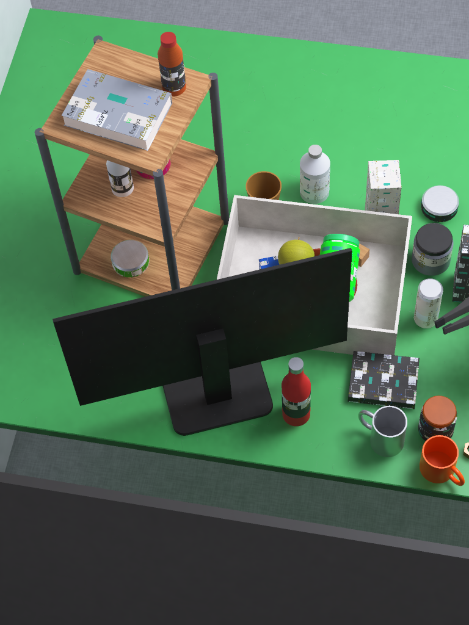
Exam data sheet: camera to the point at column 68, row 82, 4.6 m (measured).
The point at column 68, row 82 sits 4.6 m from the camera.
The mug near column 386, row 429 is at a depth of 3.91 m.
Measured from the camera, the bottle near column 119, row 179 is 3.84 m away.
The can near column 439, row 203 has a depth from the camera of 4.24 m.
